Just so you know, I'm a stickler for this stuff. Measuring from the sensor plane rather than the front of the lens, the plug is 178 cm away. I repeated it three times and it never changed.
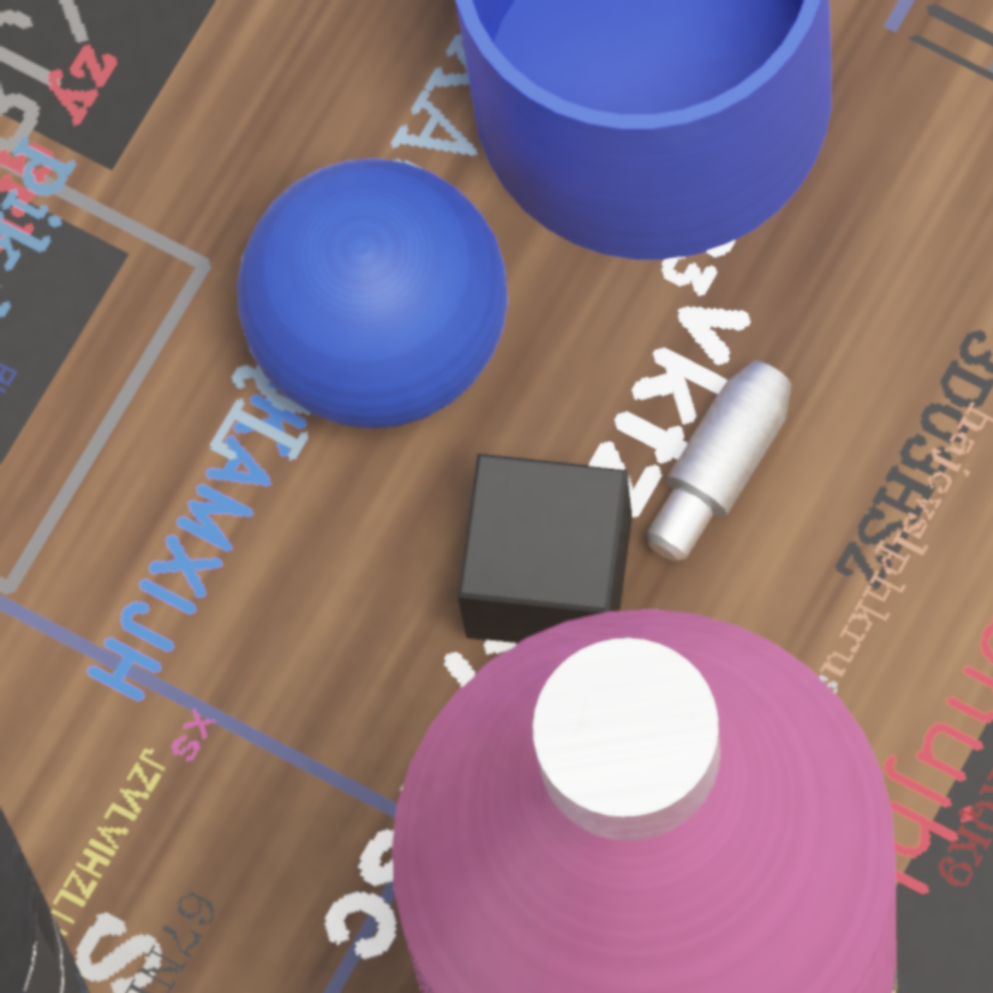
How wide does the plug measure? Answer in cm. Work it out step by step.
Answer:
Depth = 178.0 cm, as given
Opposite edges: (688, 444), (746, 479)
Apparent span = √((746 − 688)² + (479 − 444)²) = 68 px
Focal length ≈ 6880 px
Real span = depth × apparent span / focal length = 178.0 × 68 / 6880 = 1.8 cm
